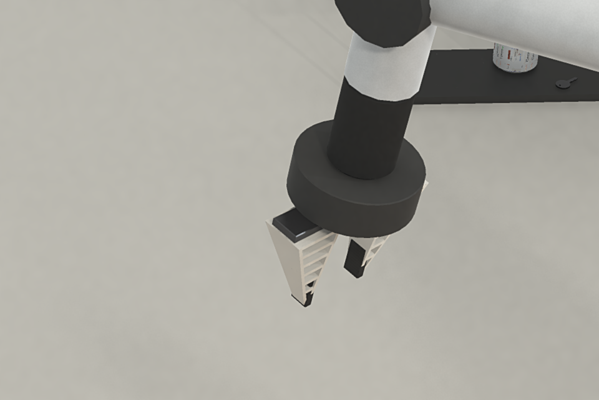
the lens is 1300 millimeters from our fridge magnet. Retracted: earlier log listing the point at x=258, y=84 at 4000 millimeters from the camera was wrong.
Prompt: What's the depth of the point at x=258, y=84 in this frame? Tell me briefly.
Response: About 2728 millimeters.

